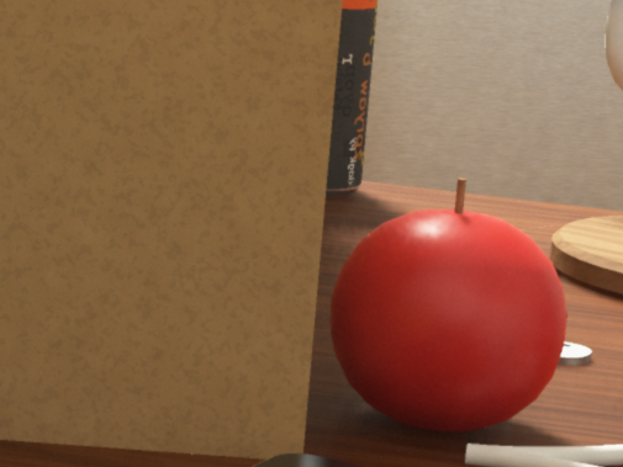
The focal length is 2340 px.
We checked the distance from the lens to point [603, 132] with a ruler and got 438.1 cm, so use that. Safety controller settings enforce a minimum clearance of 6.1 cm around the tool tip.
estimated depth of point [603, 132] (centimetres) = 438.1
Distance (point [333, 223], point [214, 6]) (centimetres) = 37.7
